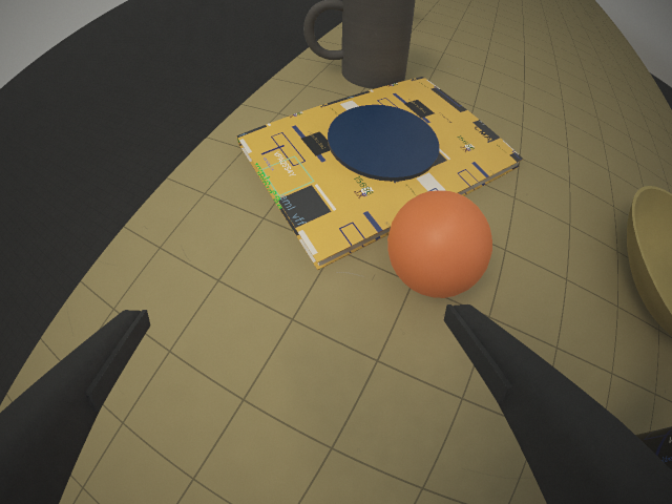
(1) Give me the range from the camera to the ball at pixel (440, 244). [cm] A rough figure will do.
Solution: About 16 cm
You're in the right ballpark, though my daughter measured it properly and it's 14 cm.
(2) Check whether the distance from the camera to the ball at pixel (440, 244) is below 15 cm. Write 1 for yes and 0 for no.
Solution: 1
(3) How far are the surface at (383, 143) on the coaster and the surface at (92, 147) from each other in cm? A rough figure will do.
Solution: About 172 cm
